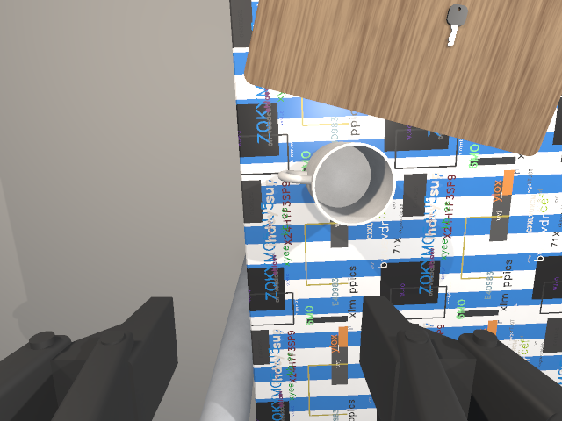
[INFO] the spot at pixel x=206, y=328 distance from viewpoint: 148.9 centimetres.
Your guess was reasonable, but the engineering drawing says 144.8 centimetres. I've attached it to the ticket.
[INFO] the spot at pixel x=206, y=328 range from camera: 144.8 centimetres.
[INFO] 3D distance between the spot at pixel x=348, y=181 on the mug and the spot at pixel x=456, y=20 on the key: 22.4 centimetres.
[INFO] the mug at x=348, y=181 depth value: 42.4 centimetres.
